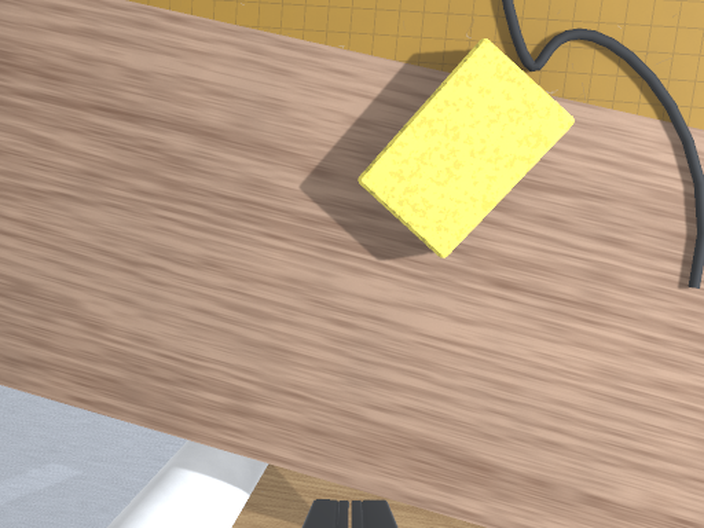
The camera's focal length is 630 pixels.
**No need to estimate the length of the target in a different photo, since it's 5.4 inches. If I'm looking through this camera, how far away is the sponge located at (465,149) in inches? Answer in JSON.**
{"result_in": 12.7}

